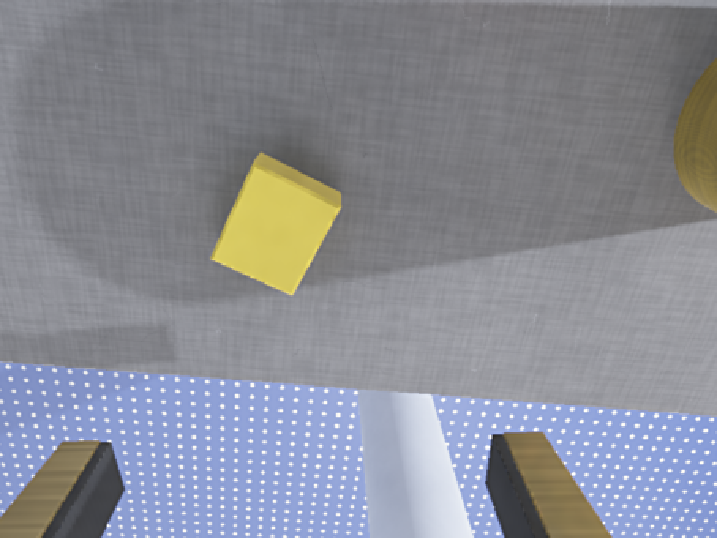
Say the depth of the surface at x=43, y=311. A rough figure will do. approx. 15 cm
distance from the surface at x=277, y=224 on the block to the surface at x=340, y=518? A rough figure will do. approx. 124 cm
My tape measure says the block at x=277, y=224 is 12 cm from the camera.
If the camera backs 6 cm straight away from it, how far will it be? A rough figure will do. 18 cm
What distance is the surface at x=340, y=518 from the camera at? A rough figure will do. approx. 116 cm
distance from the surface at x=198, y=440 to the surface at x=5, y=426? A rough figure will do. approx. 43 cm
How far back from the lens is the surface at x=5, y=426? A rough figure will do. approx. 99 cm
